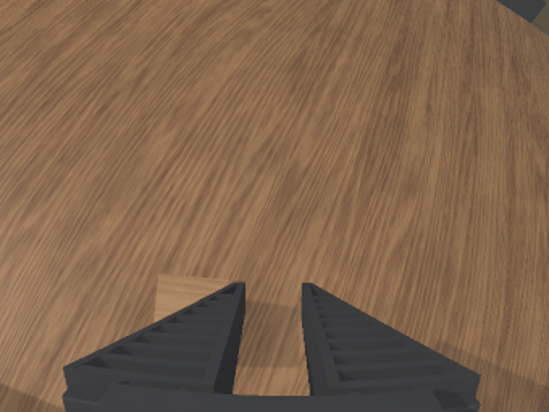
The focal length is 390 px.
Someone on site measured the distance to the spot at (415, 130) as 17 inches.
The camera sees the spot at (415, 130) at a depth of 17 inches.
